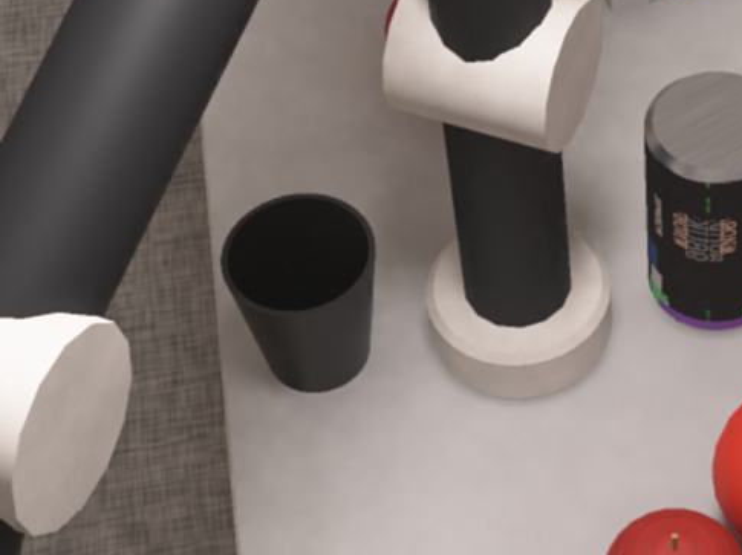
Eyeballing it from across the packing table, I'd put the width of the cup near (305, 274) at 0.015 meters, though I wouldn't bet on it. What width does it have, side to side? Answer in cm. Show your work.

Depth ~ 106.1 cm
Opposite edges: (246, 323), (374, 257)
Apparent size = sqrt((374 - 246)**2 + (323 - 257)**2) = 144 px
Focal length ~ 2330 px
Actual size = depth * apparent size / focal length = 106.1 * 144 / 2330 = 6.6 cm
